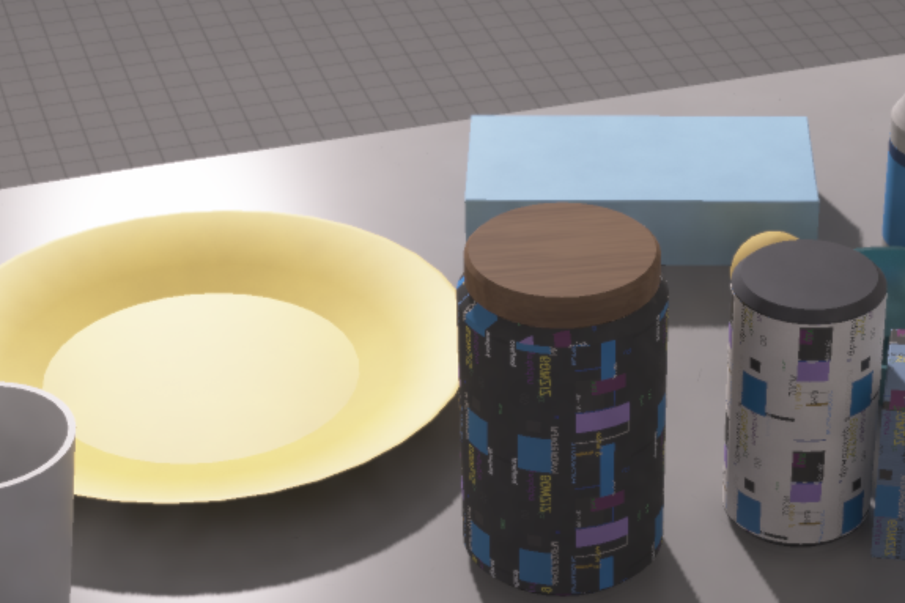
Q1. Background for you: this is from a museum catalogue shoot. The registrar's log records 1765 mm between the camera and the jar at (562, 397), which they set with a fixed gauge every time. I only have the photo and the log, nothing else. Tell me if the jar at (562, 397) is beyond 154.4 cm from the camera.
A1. yes

